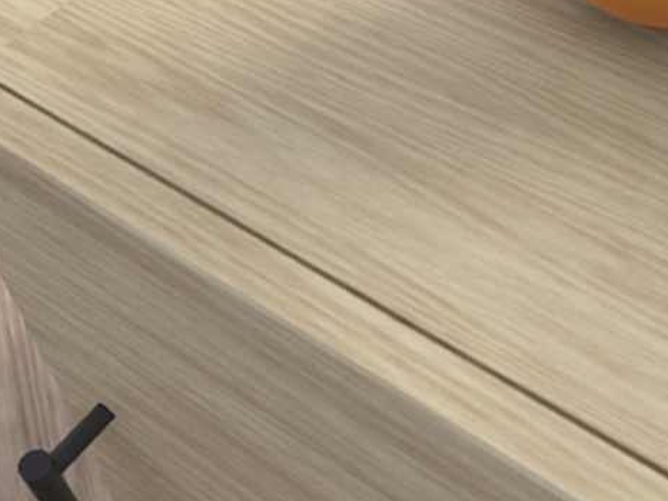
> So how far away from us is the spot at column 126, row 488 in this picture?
392 mm.
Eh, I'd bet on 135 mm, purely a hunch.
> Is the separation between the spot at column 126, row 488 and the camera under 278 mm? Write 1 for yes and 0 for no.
0
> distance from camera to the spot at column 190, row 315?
205 mm.
